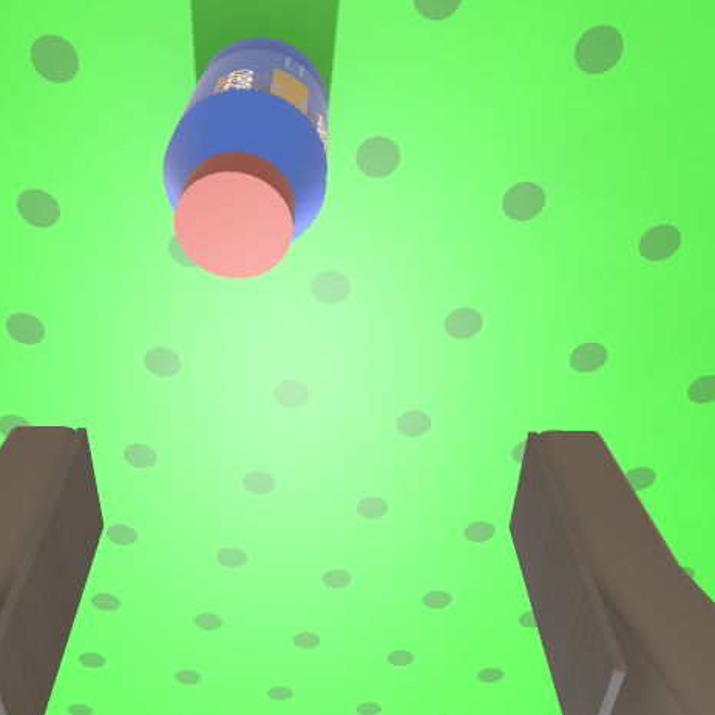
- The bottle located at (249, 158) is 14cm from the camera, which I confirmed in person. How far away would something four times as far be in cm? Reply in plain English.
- That comes to 56cm.
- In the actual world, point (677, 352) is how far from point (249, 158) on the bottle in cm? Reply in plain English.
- Straight line: 16.4cm.
